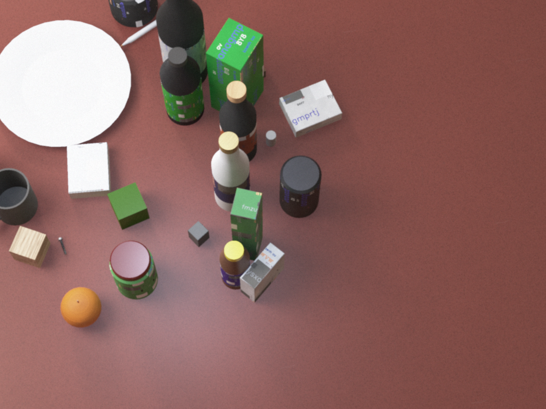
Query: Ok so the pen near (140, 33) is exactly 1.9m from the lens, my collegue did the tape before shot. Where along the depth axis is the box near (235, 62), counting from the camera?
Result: Depth: 1.69m.
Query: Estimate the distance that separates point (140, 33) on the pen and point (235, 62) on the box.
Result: I get 0.27m.
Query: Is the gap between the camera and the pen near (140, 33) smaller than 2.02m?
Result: yes
